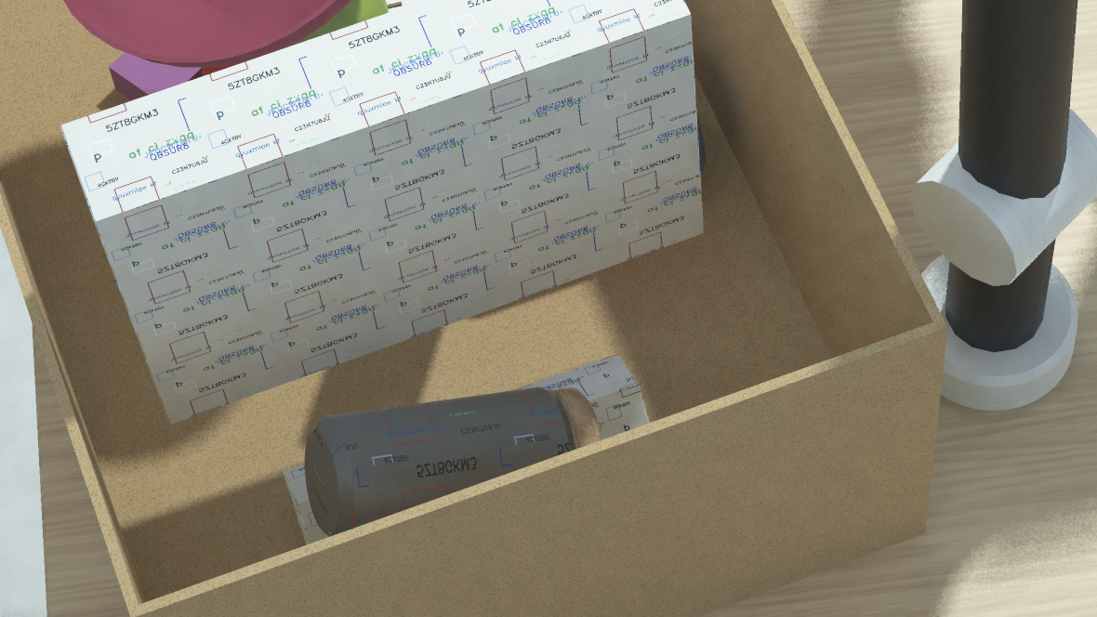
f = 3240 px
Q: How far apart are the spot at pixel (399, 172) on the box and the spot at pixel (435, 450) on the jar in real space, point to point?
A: 15 centimeters
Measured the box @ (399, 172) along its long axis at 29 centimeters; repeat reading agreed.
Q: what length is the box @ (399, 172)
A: 29 centimeters
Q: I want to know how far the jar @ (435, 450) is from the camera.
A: 160 centimeters
